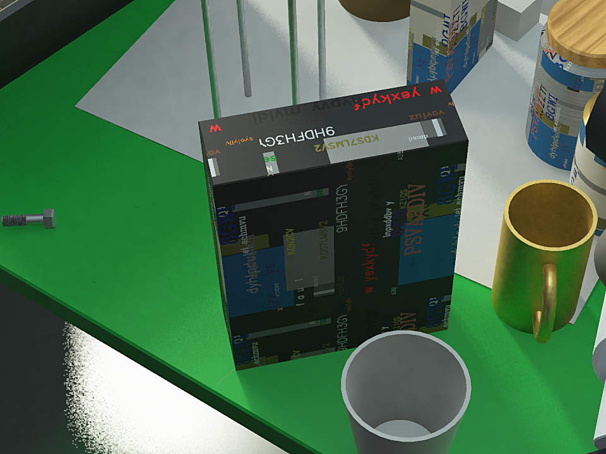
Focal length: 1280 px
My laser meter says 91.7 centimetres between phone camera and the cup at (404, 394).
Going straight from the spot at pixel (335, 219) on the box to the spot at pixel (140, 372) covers 103.7 centimetres.
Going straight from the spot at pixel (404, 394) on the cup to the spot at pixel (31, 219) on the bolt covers 35 centimetres.
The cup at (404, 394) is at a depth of 91.7 centimetres.
